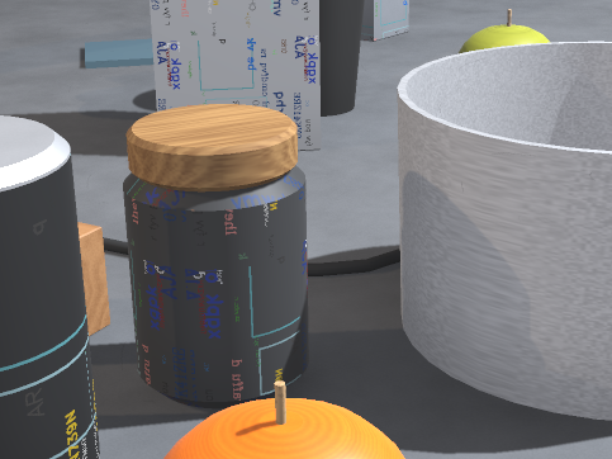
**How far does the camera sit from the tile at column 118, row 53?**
About 937mm

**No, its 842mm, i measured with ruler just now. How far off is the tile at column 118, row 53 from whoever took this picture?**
842mm

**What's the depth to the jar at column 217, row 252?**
About 345mm

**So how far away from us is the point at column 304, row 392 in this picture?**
About 379mm

